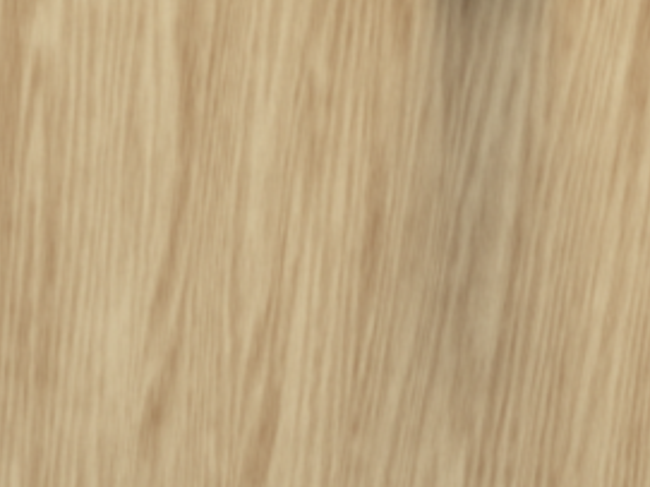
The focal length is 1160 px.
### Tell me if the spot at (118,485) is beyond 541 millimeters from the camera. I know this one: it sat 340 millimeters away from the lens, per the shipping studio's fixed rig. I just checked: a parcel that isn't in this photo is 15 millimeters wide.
No

